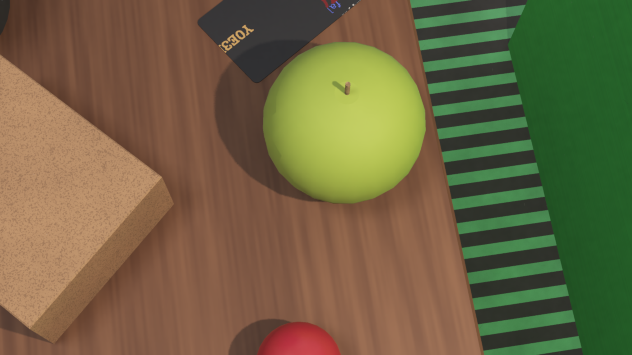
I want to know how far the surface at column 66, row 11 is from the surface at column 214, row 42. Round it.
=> 0.09 meters or so.
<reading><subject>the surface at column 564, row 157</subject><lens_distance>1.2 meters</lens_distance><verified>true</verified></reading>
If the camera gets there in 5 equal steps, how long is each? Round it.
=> It works out to 0.24 meters.
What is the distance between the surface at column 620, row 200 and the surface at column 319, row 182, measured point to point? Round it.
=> It comes to 0.66 meters.
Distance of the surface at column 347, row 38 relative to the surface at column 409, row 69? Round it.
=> It comes to 0.04 meters.
